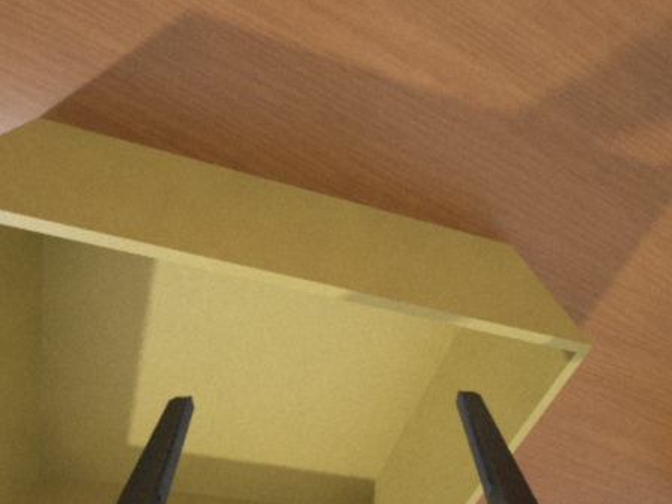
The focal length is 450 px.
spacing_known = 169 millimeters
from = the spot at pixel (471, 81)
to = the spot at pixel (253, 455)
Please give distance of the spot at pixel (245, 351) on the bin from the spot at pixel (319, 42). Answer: Around 108 millimeters.
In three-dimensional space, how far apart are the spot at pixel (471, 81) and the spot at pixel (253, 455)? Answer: 169 millimeters.
